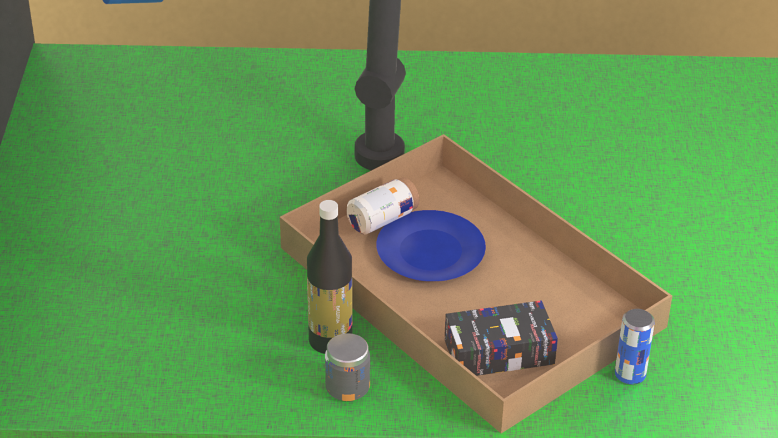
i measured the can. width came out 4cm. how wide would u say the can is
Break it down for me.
True size = 4.0 cm (given)
No estimate is needed, so the answer is 4.0 cm.
